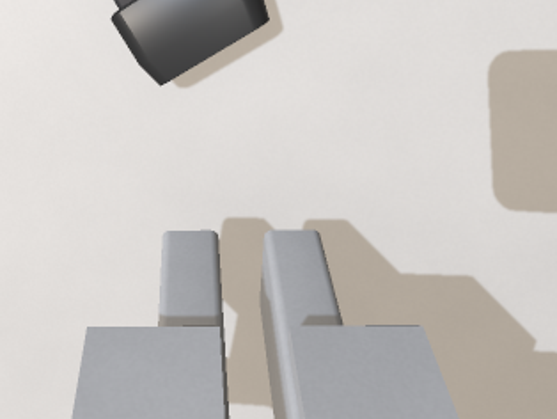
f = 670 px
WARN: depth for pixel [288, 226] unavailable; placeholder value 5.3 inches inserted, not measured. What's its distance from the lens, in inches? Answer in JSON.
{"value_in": 6.2}

